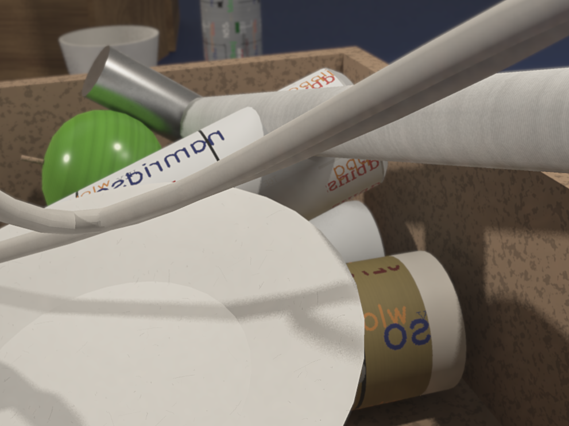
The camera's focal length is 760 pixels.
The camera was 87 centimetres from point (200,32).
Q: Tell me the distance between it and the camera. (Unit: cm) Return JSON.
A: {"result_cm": 87}
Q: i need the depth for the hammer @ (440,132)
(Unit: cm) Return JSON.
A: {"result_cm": 16.1}
